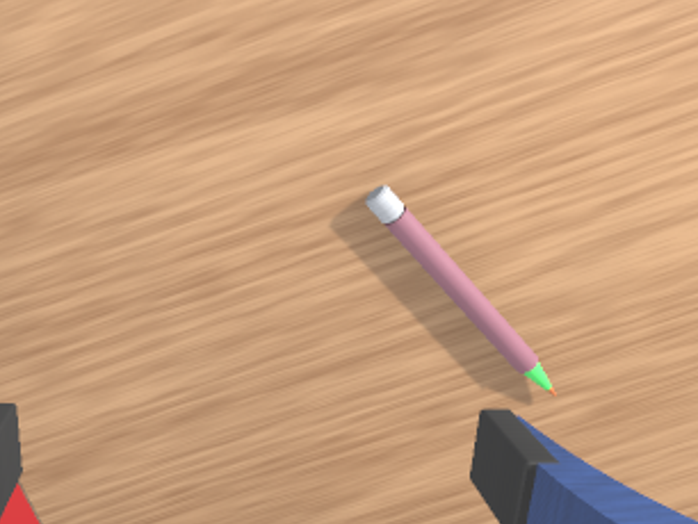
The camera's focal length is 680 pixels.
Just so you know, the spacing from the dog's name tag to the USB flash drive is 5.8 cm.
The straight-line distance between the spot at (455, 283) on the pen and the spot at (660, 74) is 9 cm.
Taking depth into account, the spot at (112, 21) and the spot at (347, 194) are 9.1 cm apart.
